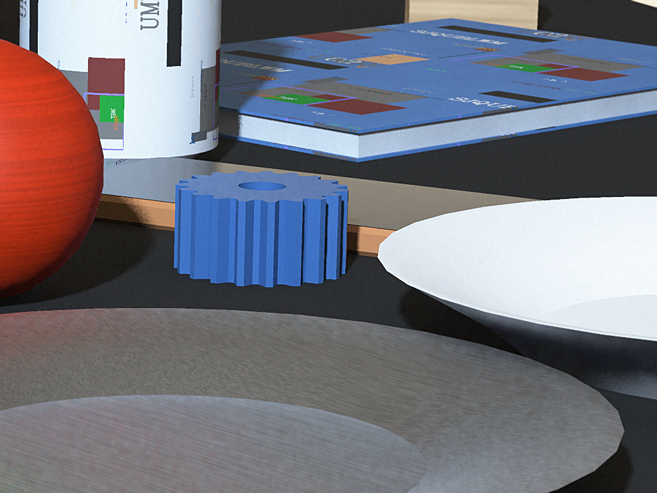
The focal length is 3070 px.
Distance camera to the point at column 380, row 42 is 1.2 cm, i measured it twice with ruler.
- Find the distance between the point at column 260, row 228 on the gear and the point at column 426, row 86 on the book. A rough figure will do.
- 0.3m.
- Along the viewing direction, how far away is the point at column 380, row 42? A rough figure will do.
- About 1.2m, going by the photo. Is 1.2 cm a typo?
